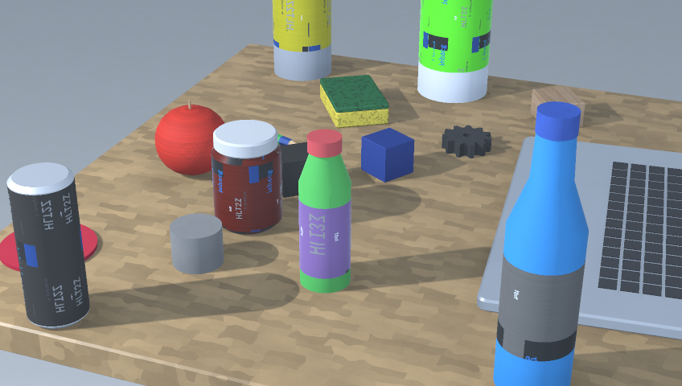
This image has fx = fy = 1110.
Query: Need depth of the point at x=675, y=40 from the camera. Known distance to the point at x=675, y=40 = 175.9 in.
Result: 175.9 in
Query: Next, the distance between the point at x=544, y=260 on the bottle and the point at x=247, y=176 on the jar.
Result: ~14 in
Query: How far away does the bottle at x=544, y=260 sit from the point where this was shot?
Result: ~31.5 in
